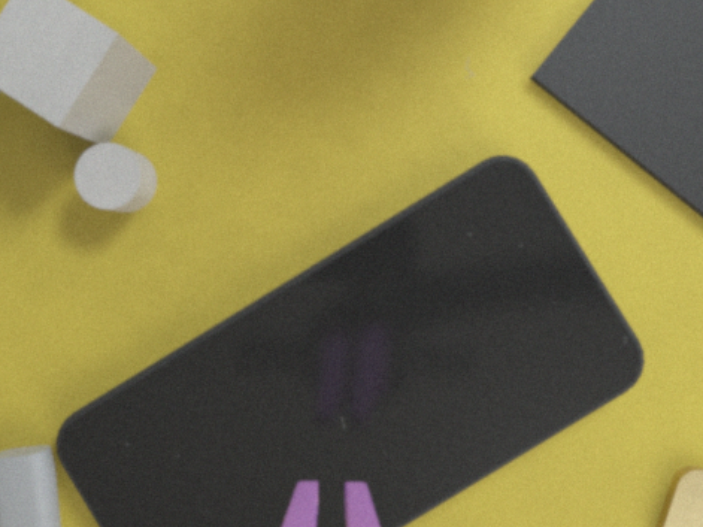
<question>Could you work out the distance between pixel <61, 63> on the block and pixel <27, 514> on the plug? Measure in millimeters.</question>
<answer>about 125 millimetres</answer>
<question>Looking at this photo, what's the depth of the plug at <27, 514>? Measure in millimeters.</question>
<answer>about 165 millimetres</answer>
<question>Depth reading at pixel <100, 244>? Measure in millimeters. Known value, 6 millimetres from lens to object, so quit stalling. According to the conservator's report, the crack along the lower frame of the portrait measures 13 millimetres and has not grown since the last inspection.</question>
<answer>I think there's been a mix-up: it looks like 172 millimetres, not 6 millimetres.</answer>
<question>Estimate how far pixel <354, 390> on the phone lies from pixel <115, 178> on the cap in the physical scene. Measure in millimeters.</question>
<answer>about 89 millimetres</answer>
